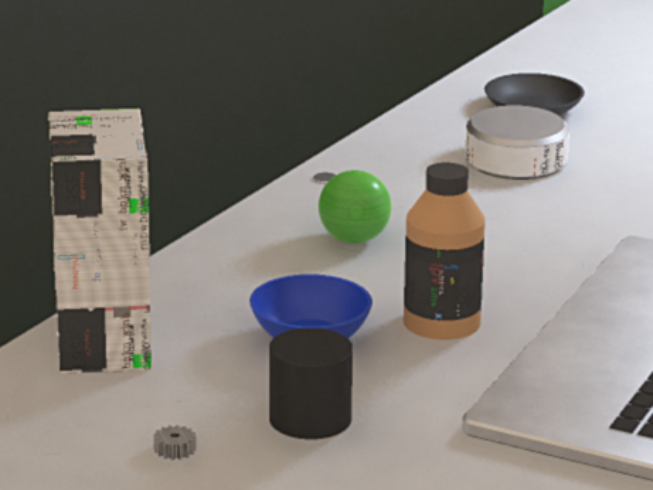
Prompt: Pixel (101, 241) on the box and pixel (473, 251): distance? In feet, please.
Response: 0.9

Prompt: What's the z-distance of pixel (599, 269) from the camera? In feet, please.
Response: 5.9

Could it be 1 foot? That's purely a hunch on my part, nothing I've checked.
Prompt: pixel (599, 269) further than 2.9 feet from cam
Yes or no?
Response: Yes.

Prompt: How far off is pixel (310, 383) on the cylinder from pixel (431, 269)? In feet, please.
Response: 0.6

